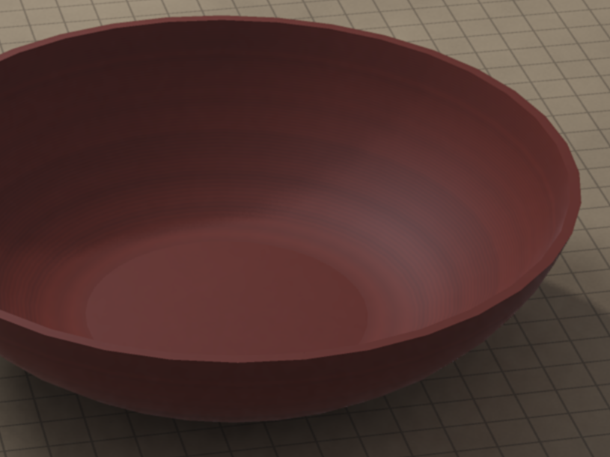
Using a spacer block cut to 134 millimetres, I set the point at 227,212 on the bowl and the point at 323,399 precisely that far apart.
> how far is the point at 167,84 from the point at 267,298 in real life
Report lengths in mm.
82 millimetres
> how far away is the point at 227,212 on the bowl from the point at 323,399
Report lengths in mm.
134 millimetres
